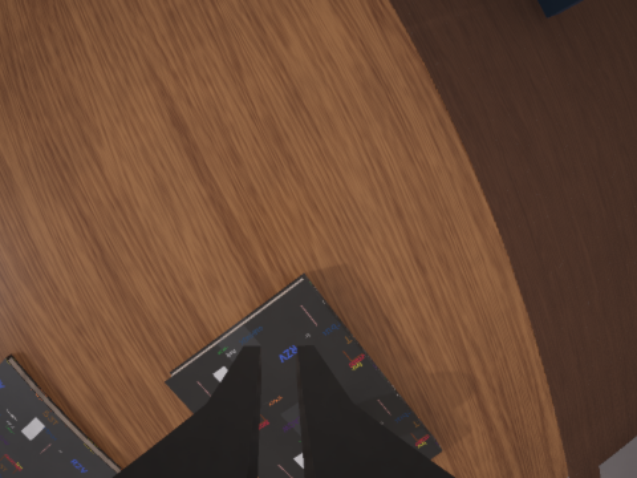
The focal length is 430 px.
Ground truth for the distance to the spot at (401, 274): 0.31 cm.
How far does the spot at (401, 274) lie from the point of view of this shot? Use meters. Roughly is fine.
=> 0.31 cm can't be right. It looks like about 0.31 metres.
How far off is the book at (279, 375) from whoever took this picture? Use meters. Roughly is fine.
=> 0.29 metres
